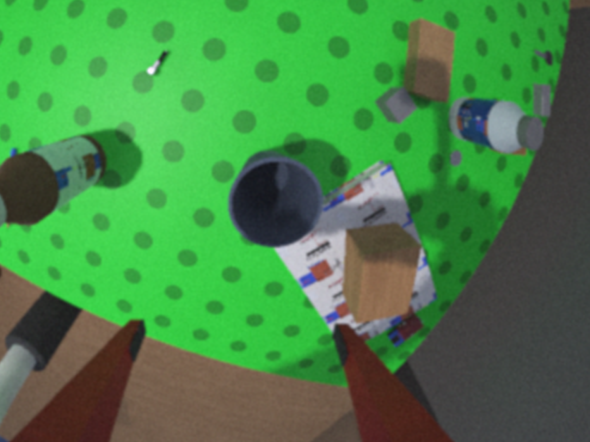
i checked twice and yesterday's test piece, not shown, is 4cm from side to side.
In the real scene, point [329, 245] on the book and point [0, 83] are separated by 42cm, point to point.
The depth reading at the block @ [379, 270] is 27cm.
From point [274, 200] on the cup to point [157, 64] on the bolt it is 17cm.
